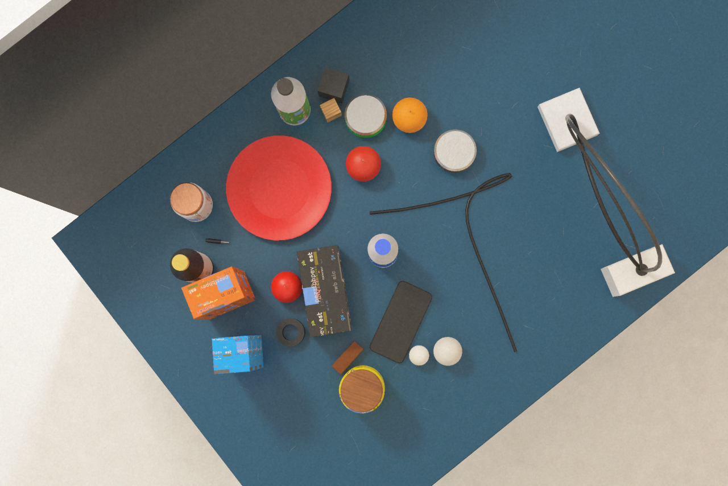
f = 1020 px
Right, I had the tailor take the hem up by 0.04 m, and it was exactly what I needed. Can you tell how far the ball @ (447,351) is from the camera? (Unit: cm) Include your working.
Real size: about 5.5 cm
Edges: (437, 361), (457, 341)
Apparent size = sqrt((457 - 437)^2 + (361 - 341)^2) = 28 px
Depth = focal length * real size / apparent size = 1020 * 5.5 / 28 = 200.4 cm
